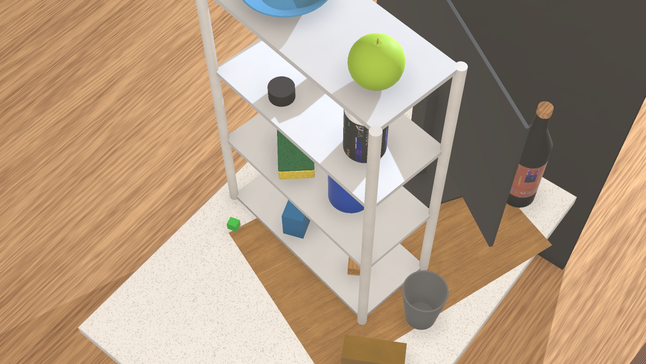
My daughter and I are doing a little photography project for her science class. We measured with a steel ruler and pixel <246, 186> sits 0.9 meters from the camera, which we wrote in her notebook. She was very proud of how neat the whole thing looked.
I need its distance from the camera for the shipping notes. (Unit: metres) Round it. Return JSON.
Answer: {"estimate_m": 0.9}
